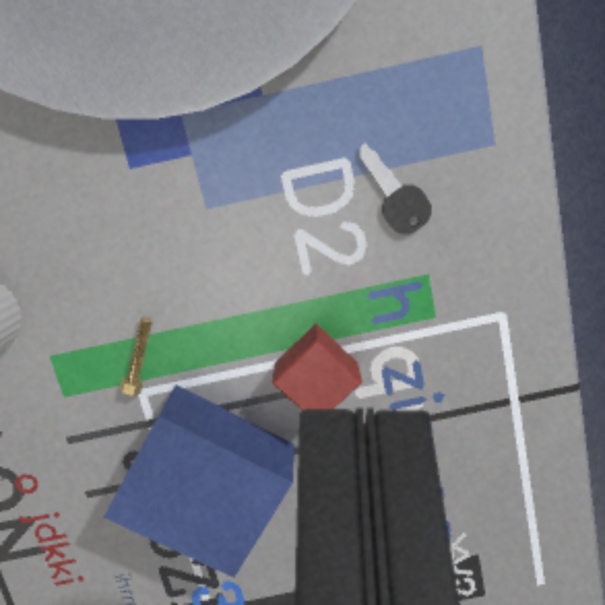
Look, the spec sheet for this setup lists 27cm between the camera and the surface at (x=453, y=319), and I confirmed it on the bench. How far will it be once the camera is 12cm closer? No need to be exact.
15cm.
